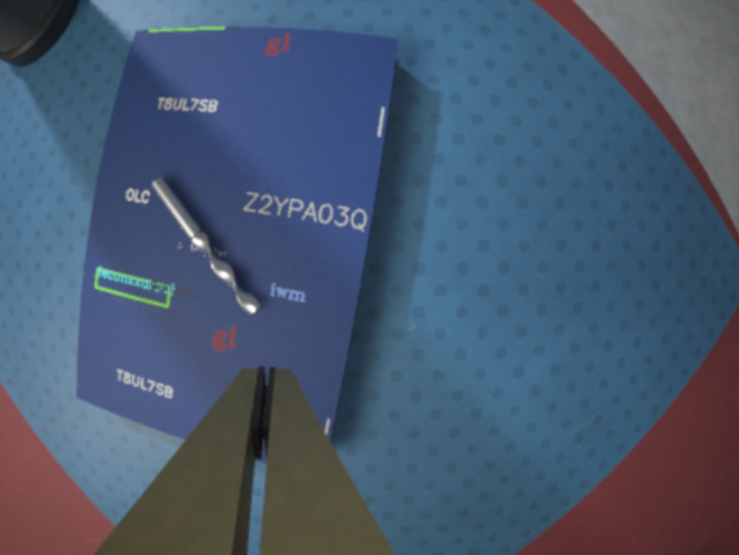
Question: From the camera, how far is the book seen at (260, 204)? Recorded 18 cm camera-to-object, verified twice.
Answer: 18 cm.

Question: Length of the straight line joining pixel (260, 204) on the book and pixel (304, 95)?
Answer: 5.5 cm.

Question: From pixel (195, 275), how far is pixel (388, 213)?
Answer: 9.8 cm.

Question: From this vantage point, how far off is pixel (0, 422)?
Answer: 21.8 cm.

